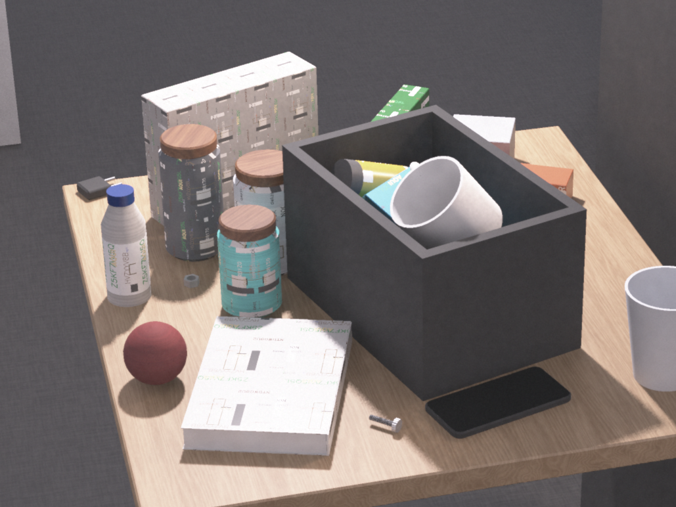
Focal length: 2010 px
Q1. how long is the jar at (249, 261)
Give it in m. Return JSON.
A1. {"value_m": 0.12}

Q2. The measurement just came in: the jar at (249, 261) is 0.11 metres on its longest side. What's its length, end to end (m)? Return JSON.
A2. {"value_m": 0.11}

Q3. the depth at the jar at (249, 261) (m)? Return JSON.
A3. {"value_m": 1.95}

